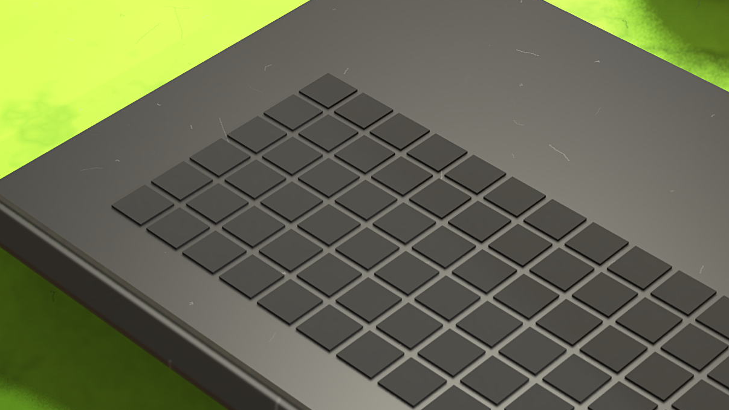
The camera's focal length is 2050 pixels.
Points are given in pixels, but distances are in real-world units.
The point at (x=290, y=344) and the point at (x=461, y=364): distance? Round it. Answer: I'd say 6cm.
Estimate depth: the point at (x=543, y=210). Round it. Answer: It's 73cm away.
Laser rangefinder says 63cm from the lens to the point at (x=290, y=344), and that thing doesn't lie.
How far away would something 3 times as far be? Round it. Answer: That comes to 189cm.
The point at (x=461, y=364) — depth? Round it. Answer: 62cm from the camera.
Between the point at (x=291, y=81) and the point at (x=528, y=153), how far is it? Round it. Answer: I get 9cm.
